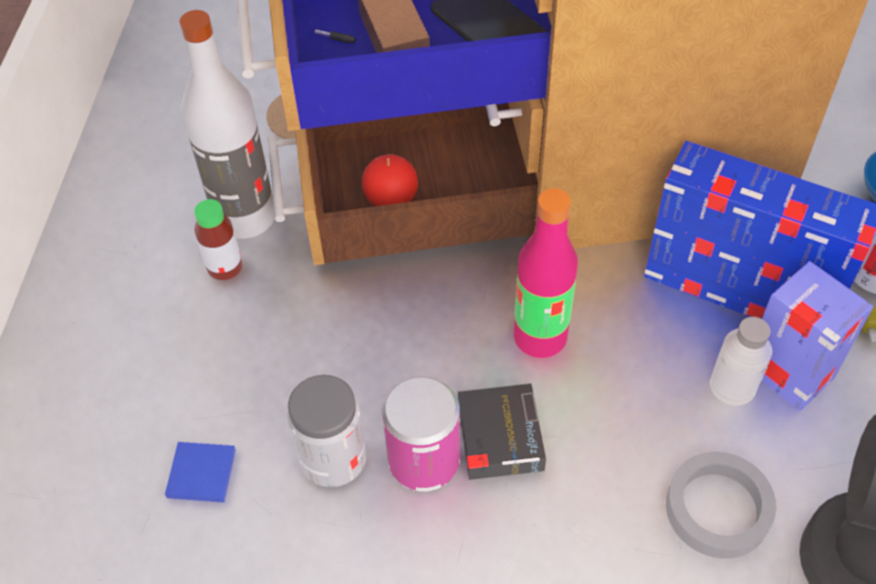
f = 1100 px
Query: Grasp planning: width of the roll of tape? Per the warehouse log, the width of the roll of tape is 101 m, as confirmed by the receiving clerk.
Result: That 101 m doesn't fit this picture. I'd estimate 101 mm.
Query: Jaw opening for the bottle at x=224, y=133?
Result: 74 mm
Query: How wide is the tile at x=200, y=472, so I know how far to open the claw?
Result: 61 mm
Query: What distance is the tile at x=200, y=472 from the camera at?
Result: 1119 mm
